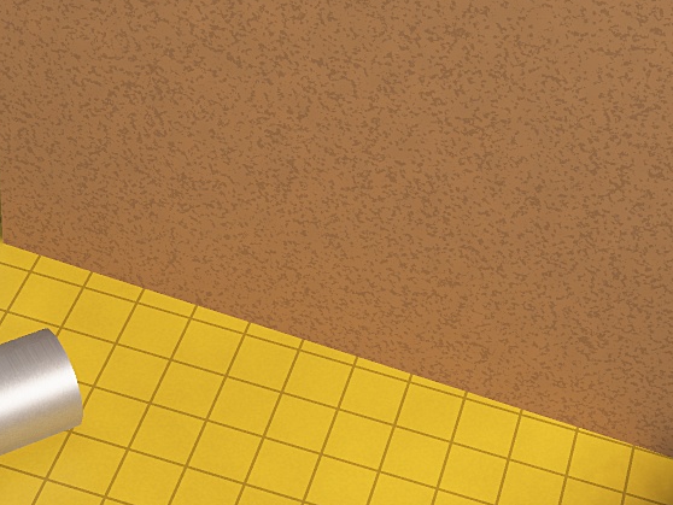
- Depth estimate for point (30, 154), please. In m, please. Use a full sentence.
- The distance from the camera to point (30, 154) is 0.46m.
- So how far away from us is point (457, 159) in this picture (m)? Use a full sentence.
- Seen from the camera, point (457, 159) lies at a depth of 0.412m.
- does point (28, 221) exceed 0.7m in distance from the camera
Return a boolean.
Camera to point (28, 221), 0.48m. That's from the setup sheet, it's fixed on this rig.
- false
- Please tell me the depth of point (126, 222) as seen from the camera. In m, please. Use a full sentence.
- The range from the camera to point (126, 222) is 0.467m.
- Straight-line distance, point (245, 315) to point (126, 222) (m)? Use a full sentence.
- The direct distance between point (245, 315) and point (126, 222) works out to 0.043m.
